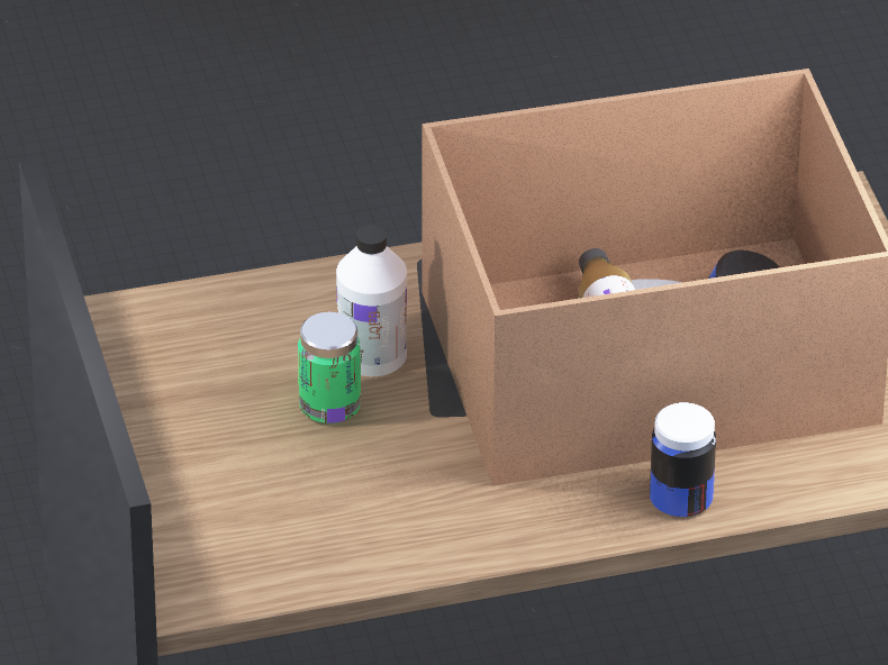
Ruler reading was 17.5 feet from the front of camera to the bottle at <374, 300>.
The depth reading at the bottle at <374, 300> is 17.5 feet.
